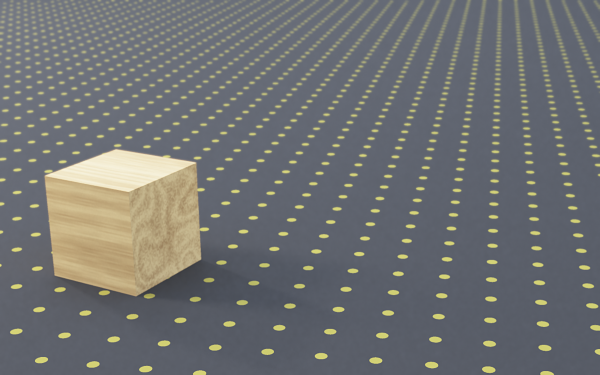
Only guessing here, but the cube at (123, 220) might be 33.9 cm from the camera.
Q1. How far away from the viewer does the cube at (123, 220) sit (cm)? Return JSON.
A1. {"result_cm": 35.5}

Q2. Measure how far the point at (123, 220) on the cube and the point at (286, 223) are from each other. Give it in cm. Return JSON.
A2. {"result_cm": 9.9}

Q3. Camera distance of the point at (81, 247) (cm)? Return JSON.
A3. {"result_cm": 37}

